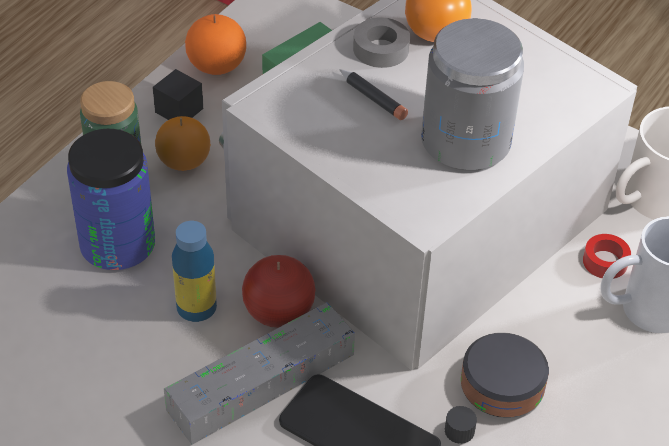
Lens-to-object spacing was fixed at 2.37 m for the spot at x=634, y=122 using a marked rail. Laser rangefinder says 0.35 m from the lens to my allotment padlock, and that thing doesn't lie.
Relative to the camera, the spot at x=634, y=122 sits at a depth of 2.37 m.
